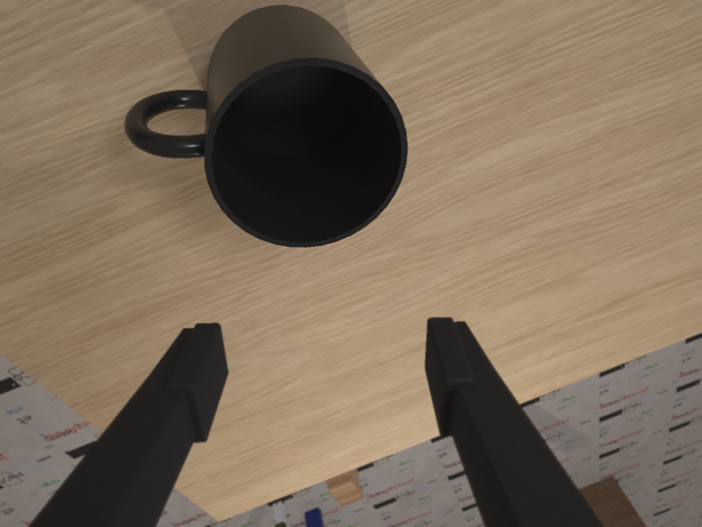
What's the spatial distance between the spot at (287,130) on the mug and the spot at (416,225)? 12.7 cm
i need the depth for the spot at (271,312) 40 cm
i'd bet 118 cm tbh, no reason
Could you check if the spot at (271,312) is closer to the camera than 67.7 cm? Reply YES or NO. YES
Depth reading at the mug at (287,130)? 30.6 cm
